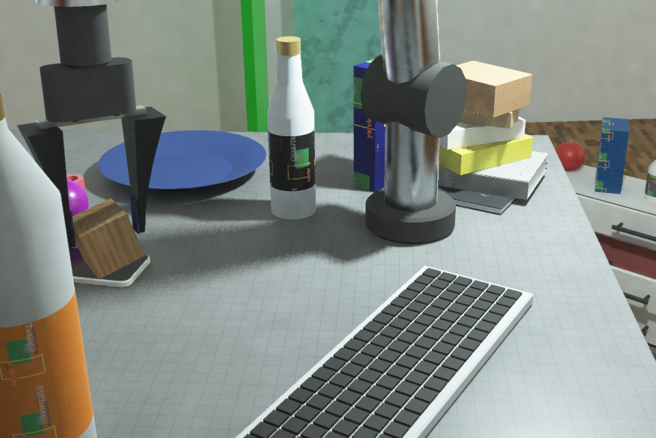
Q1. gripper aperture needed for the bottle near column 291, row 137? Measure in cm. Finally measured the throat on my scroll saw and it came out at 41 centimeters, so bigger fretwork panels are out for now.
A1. 5.8 cm

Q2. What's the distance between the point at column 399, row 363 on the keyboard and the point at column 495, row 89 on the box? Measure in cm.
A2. 46.8 cm

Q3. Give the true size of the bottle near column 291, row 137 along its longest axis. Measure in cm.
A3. 23.6 cm

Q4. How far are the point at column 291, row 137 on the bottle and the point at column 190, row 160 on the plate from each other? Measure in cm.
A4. 29 cm

